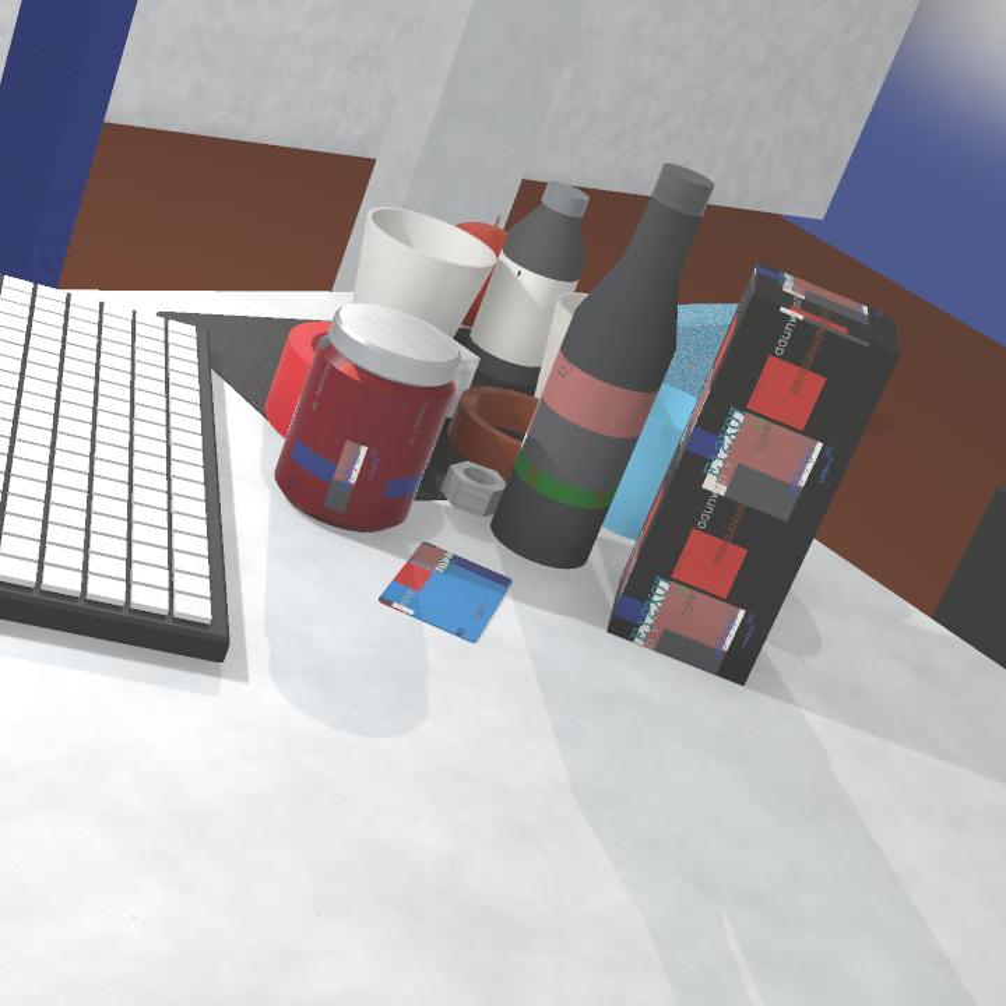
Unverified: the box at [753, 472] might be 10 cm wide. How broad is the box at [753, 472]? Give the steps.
Depth ≈ 95.7 cm
Opposite edges: (679, 444), (827, 508)
Size in the image = √((827 − 679)² + (508 − 444)²) = 161 px
Focal length ≈ 1840 px
Physical size = depth × size in the image ÷ focal length = 95.7 × 161 ÷ 1840 = 8.4 cm
